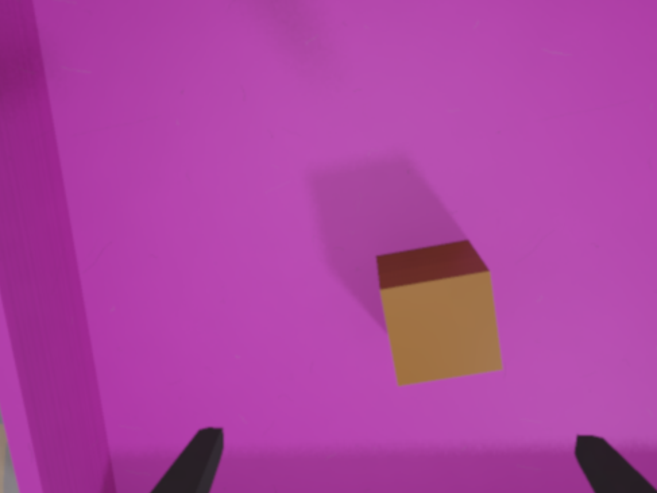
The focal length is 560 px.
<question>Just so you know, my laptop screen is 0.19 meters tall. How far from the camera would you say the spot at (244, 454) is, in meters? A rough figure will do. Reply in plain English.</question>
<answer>The camera is 0.21 meters from the spot at (244, 454).</answer>
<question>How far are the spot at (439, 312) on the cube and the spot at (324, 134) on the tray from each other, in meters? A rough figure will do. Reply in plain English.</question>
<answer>roughly 0.06 meters</answer>
